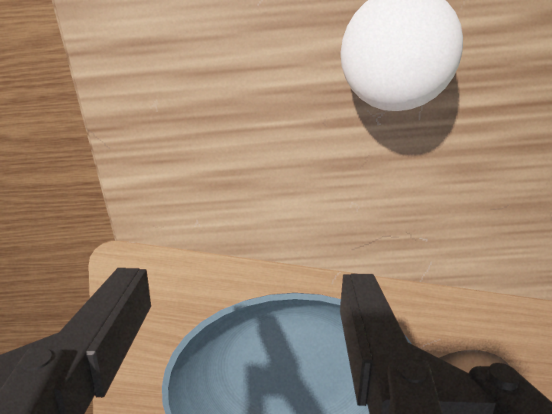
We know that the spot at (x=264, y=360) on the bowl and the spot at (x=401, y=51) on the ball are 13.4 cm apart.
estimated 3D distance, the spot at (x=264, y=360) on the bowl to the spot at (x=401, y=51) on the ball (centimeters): 13.4
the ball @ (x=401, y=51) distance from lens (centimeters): 10.1
